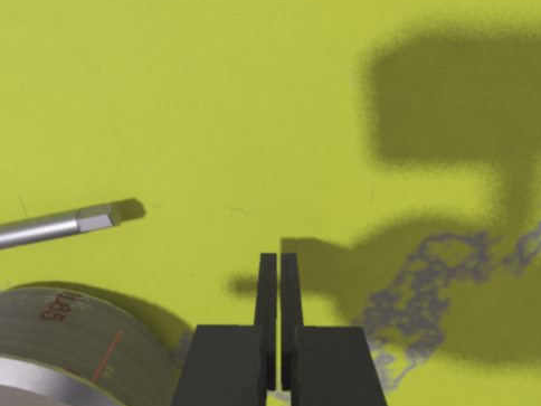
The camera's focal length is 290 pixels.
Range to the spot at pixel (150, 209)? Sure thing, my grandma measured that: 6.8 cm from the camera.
6.8 cm
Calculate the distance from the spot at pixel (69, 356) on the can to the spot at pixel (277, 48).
7.4 cm
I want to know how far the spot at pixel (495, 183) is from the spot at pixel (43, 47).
9.8 cm
